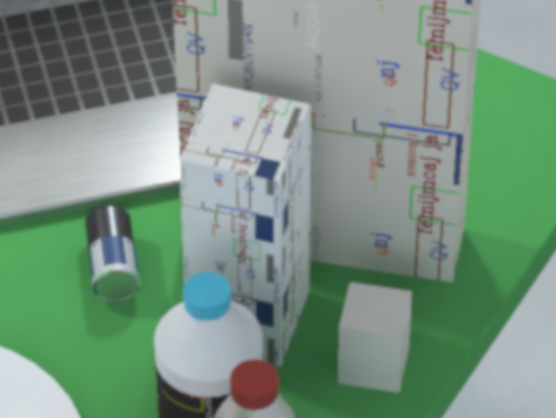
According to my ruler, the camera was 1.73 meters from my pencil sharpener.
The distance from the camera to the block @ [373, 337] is 1.92 meters.
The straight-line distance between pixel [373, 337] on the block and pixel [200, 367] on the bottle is 0.15 meters.
